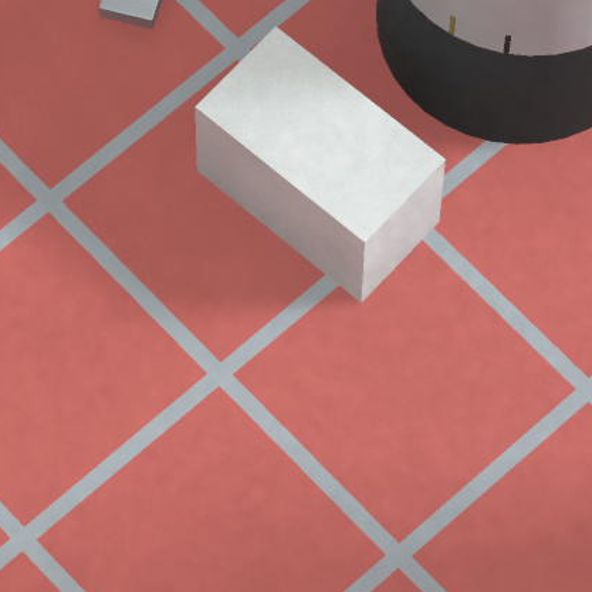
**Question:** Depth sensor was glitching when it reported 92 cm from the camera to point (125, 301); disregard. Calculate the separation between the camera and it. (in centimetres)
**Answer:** 77 cm.

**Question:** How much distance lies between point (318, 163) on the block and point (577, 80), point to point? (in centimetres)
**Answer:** 6 cm.

